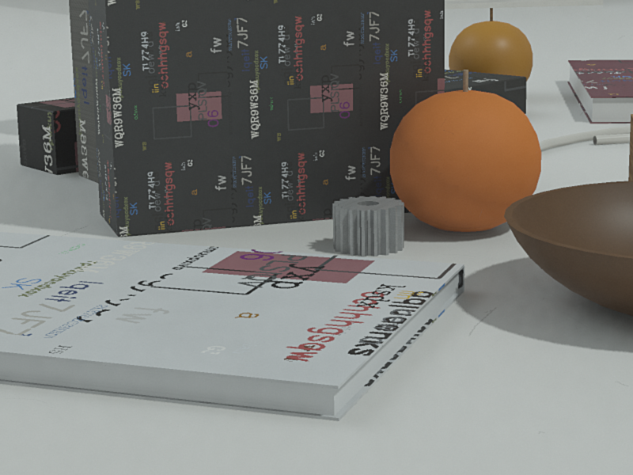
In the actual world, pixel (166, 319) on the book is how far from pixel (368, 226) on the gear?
15.6 cm
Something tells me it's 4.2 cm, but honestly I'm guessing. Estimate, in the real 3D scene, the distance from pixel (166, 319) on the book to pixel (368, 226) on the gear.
15.6 cm
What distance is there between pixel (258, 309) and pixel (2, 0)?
191.4 cm
